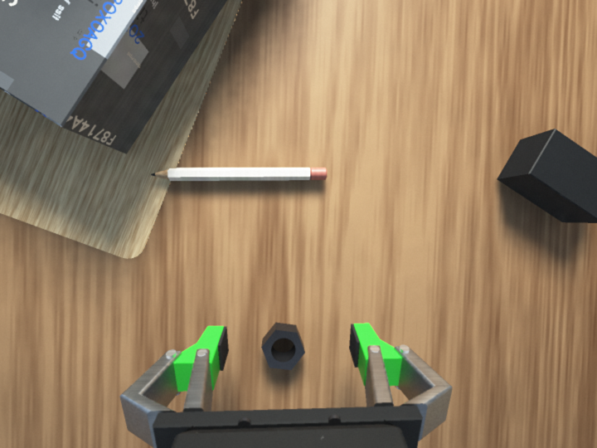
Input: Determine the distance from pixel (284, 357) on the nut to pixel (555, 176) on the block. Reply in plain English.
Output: Somewhere around 0.216 m.
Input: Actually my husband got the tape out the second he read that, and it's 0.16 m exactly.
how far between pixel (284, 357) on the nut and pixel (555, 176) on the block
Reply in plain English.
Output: I get 0.16 m.
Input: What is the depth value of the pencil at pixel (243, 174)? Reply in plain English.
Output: It's 0.138 m away.
